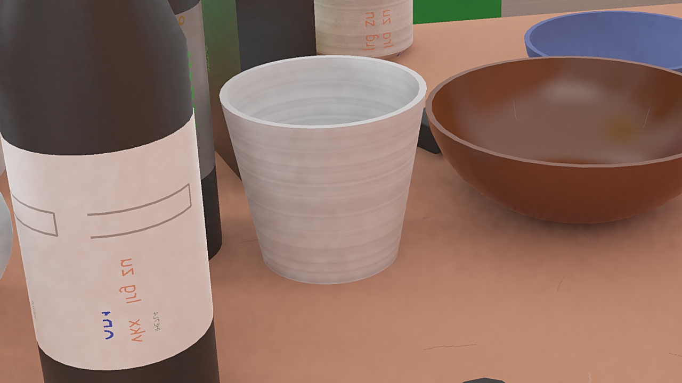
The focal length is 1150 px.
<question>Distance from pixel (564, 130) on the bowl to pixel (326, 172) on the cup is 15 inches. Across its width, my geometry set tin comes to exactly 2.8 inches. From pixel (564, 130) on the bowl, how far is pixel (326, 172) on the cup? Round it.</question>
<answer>15 inches</answer>
